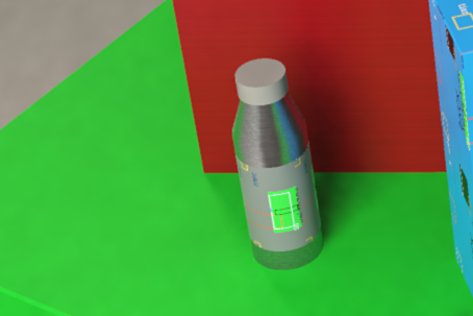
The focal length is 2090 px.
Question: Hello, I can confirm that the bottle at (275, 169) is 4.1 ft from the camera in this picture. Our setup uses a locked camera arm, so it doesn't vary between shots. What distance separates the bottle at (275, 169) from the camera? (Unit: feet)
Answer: 4.1 ft

